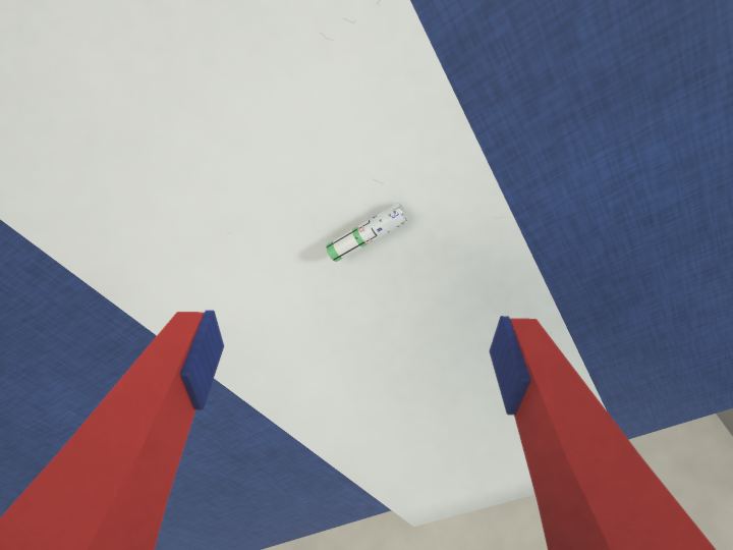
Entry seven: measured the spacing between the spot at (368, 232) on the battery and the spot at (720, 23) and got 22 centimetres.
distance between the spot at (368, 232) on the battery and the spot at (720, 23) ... 22 centimetres
